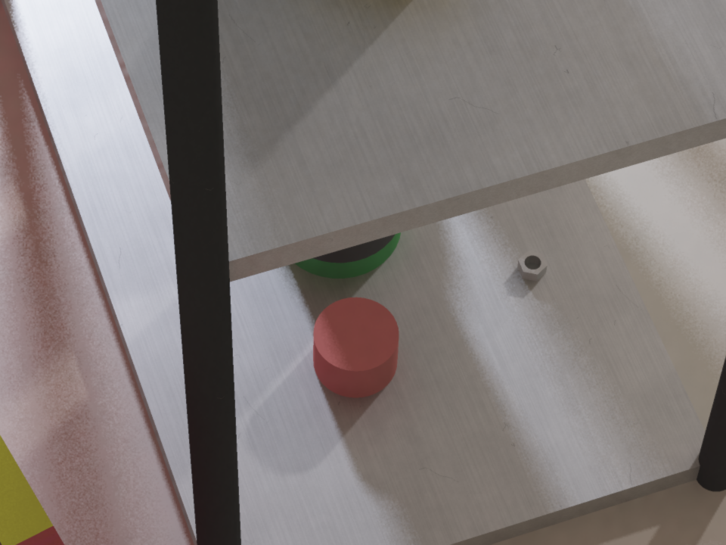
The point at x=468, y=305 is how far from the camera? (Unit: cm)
133.5 cm.
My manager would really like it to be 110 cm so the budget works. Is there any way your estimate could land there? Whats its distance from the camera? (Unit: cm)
133.5 cm.
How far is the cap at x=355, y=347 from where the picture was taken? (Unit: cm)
129.1 cm.
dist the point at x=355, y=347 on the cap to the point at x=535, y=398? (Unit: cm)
9.4 cm.
